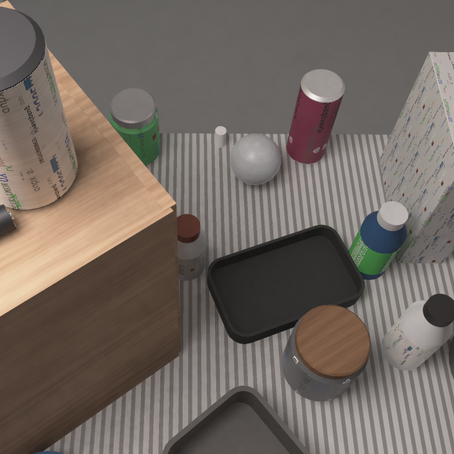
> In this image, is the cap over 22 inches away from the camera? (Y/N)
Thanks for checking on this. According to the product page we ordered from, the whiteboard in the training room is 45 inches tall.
Y
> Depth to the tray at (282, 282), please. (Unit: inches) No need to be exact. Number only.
29
